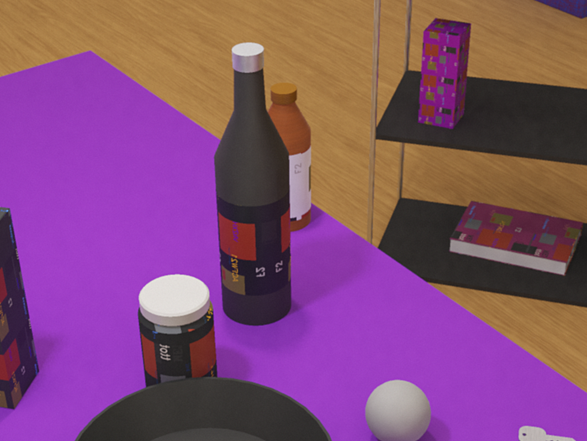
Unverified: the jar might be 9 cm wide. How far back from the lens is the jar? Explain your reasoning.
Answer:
Real span ≈ 7.1 cm
Edge pixels: (139, 333), (214, 325)
Span in pixels = √((214 − 139)² + (333 − 325)²) = 75 px
Focal length ≈ 1140 px
Distance from the camera = focal length × real span / span in pixels = 1140 × 7.1 / 75 = 107.9 cm
